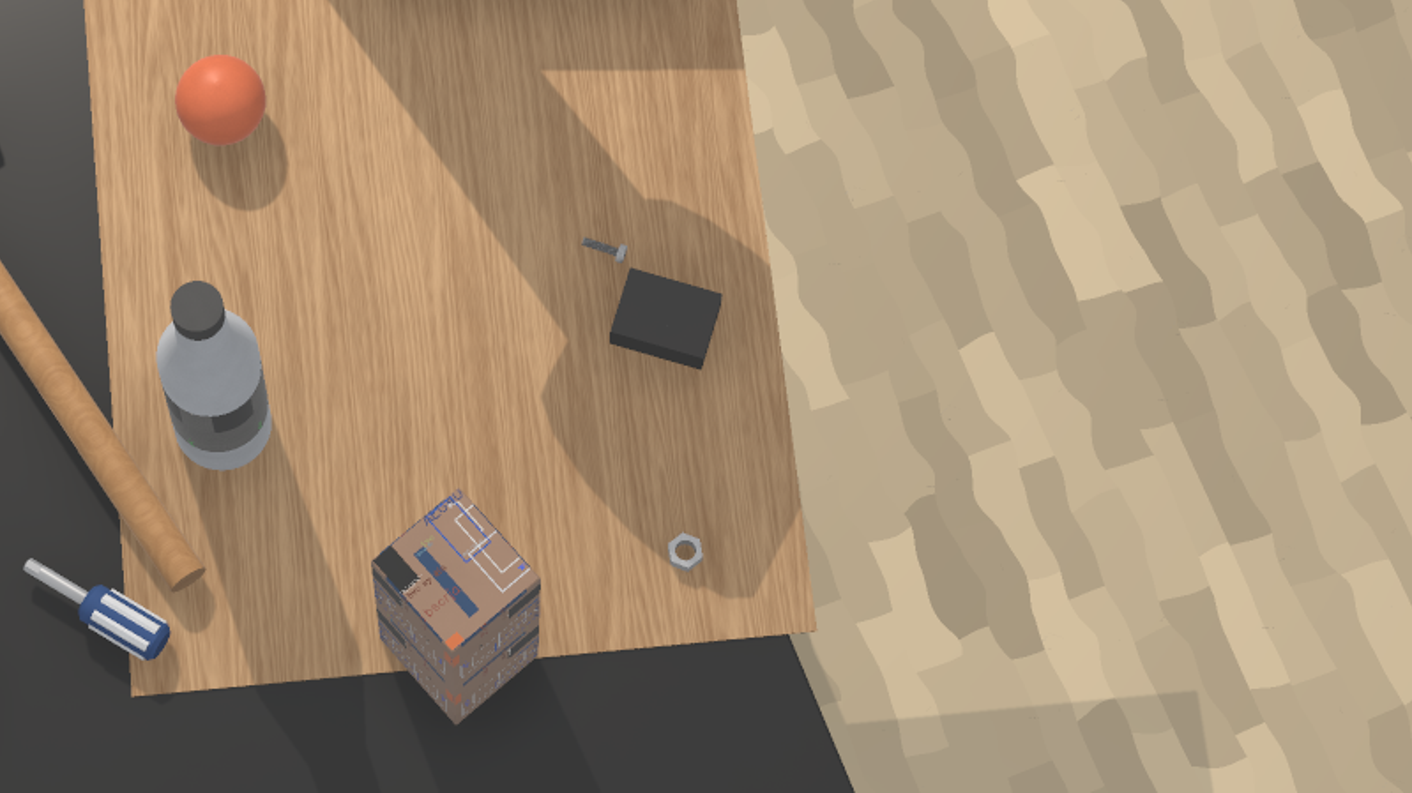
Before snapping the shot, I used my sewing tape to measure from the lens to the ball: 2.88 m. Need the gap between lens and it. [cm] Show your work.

Distance from the camera = 288.0 cm (from the question)
No estimate is needed, so the answer is 288.0 cm.
